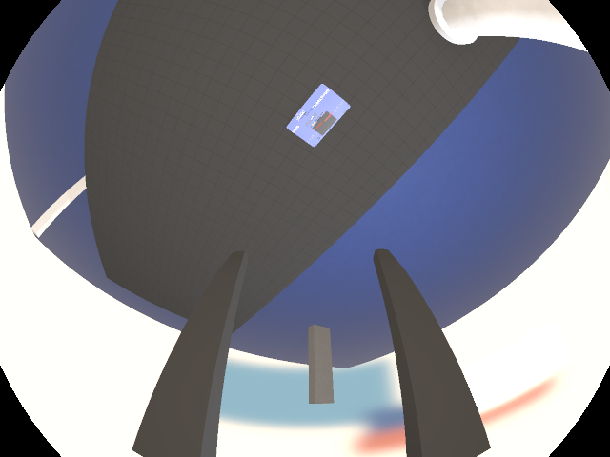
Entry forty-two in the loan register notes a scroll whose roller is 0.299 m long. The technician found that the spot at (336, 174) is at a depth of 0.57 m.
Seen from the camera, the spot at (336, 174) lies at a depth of 0.57 m.
